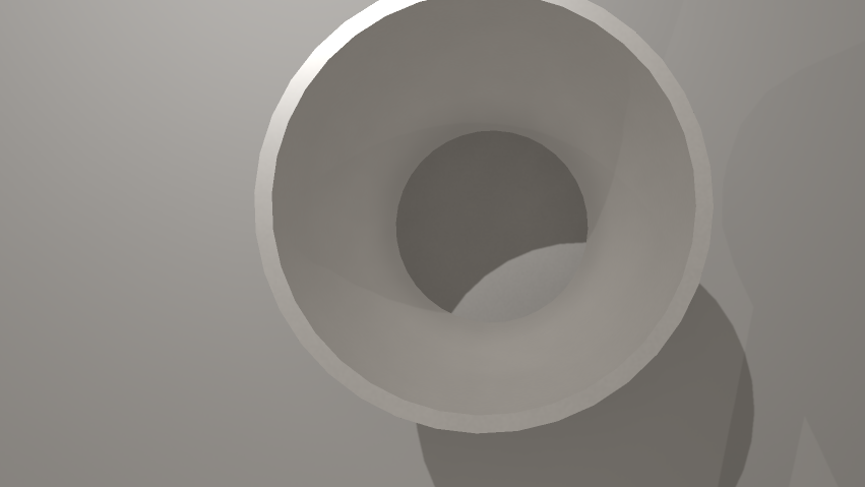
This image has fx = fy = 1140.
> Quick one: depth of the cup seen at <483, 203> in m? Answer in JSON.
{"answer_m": 0.293}
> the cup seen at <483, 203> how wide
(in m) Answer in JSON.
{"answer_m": 0.078}
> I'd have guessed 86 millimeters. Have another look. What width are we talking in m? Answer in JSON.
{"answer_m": 0.078}
